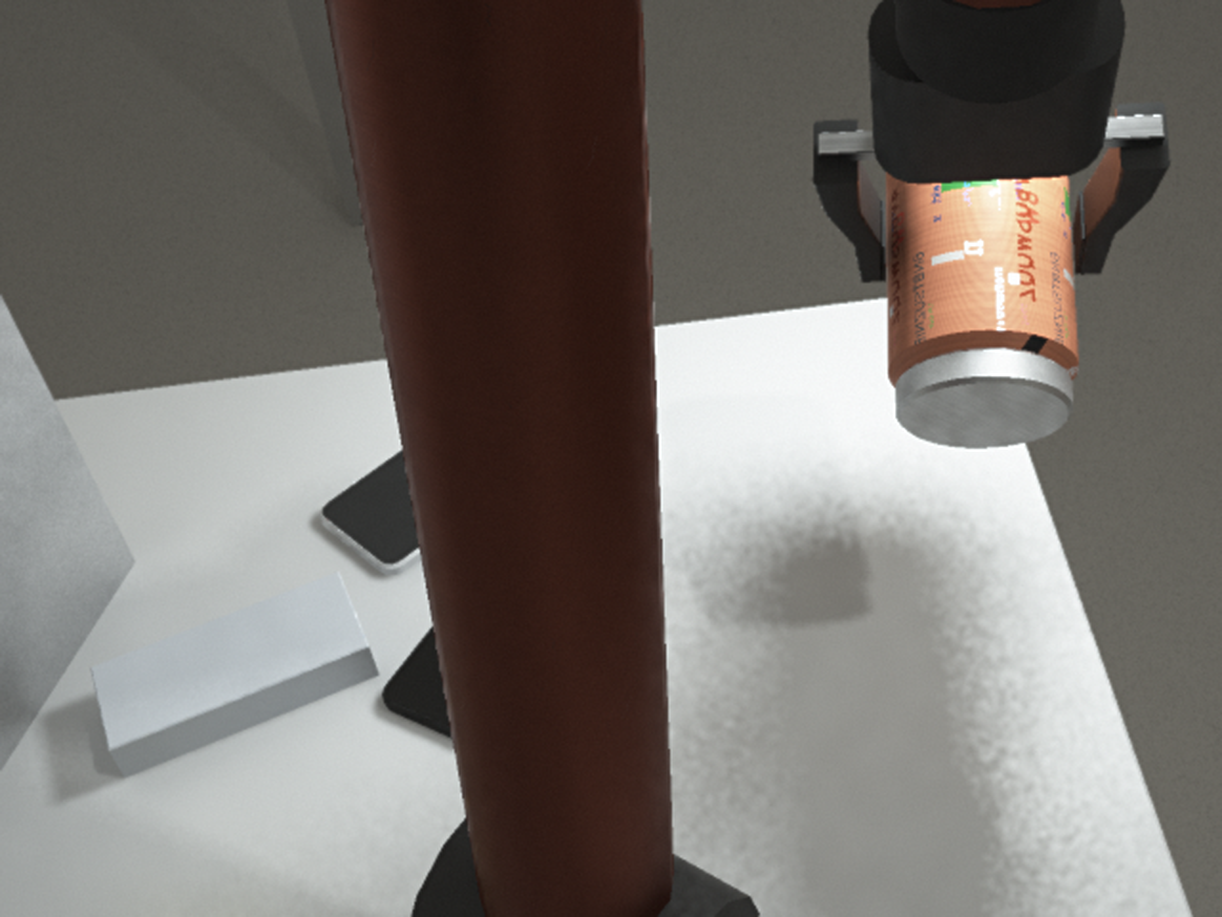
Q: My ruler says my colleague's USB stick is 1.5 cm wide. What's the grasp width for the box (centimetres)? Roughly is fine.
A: About 6 cm.
